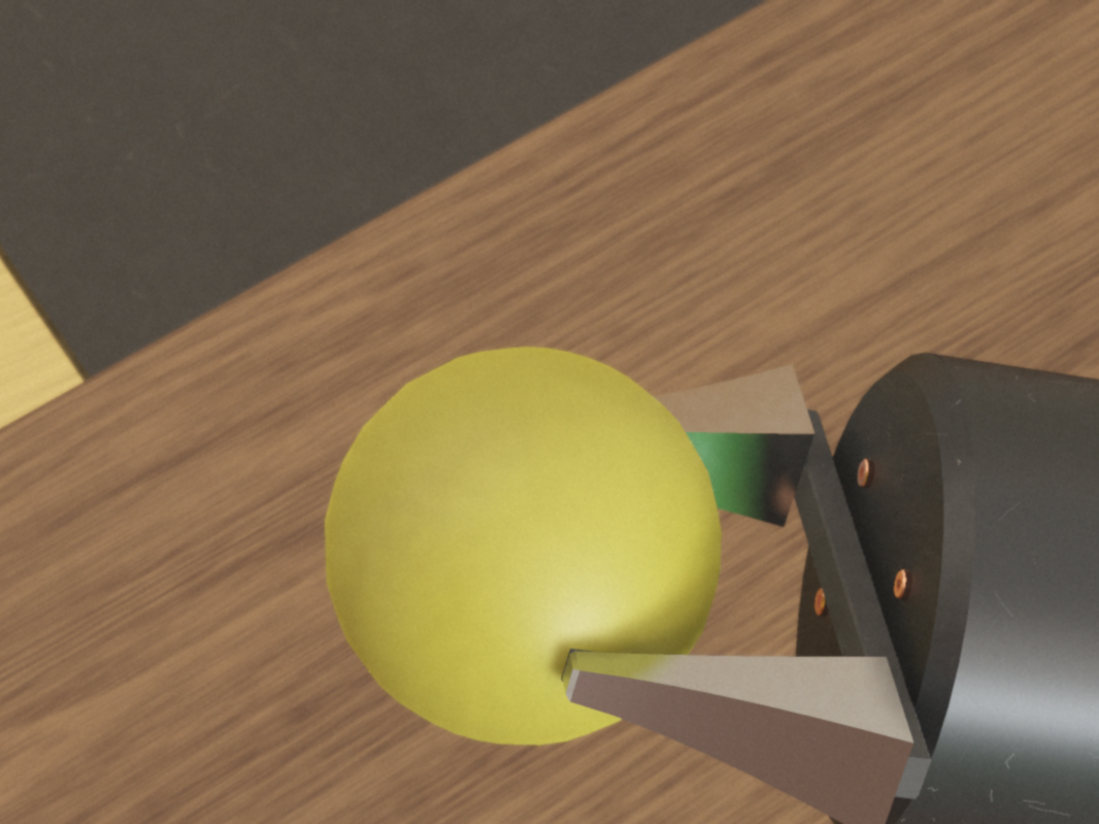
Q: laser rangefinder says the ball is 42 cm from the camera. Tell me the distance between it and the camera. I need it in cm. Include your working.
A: Depth ~ 42.0 cm (from the question)
So the depth is 42.0 cm.
